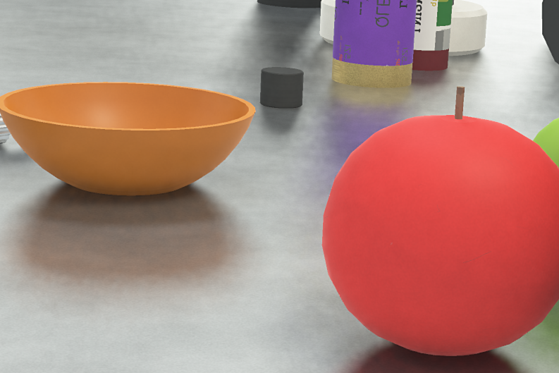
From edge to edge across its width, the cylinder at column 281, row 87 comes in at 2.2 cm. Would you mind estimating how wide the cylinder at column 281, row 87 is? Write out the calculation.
Physical size ≈ 2.2 cm (as stated)
No estimate is needed, so the answer is 2.2 cm.
